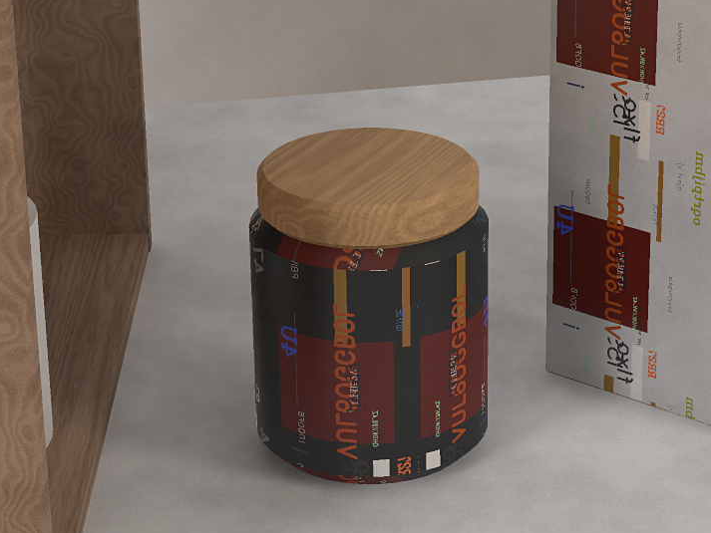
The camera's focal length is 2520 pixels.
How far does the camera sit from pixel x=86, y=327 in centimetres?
91.9 cm
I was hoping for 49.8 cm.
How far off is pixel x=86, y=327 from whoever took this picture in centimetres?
91.9 cm
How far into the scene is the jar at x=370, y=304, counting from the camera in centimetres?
79.1 cm
